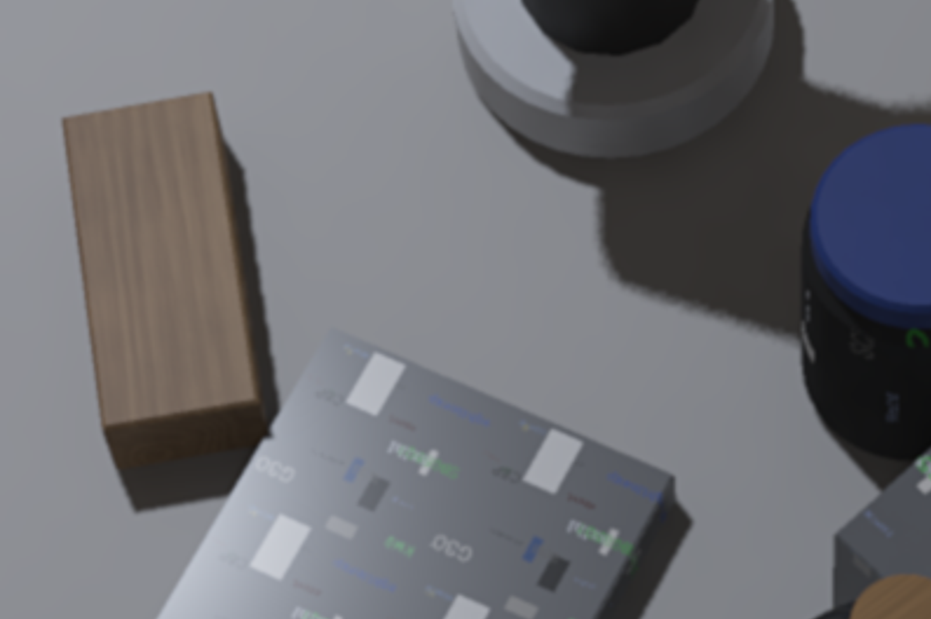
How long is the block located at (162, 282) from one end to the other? The true length of the block located at (162, 282), not its pixel size, is 13 centimeters.
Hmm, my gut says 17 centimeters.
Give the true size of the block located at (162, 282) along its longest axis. The overall length of the block located at (162, 282) works out to 13 centimeters.
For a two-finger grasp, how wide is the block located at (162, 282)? The block located at (162, 282) has a width of 6 centimeters.
